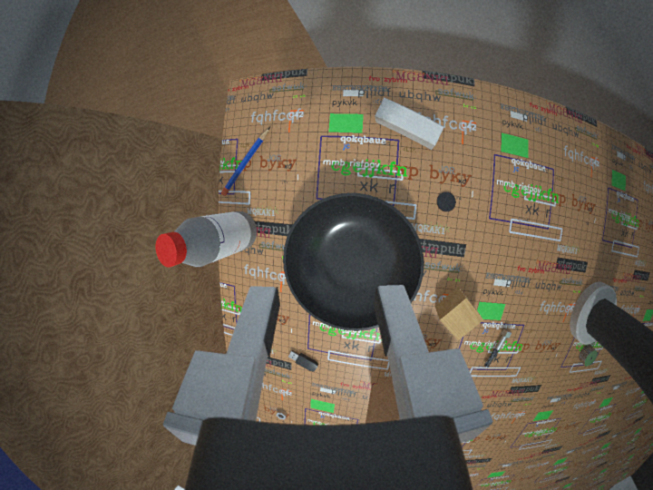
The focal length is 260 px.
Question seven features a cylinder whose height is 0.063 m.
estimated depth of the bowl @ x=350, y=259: 0.285 m
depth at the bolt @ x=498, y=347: 0.254 m
